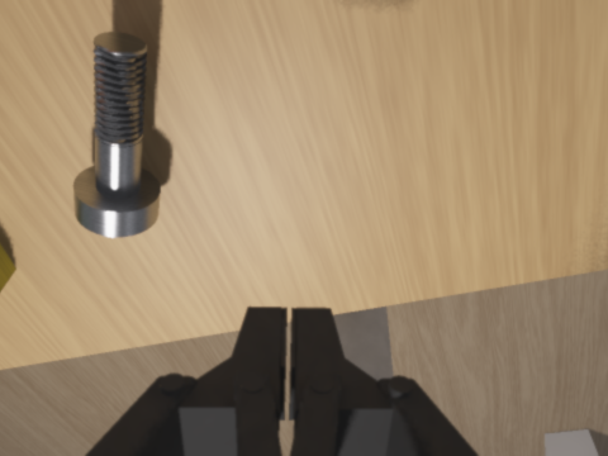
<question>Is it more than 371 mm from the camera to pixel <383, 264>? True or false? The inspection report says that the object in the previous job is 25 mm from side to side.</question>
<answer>False.</answer>
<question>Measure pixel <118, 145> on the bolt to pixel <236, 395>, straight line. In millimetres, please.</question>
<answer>109 mm.</answer>
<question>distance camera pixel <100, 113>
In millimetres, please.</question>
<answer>169 mm.</answer>
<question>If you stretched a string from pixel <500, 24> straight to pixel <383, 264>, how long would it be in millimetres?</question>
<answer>109 mm.</answer>
